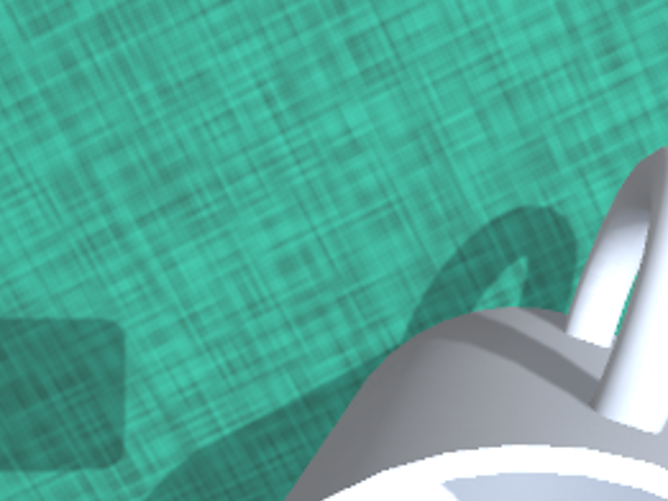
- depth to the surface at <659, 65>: 18.4 cm
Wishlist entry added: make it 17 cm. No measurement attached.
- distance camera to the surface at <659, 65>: 18.4 cm
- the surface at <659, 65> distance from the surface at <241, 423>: 12 cm
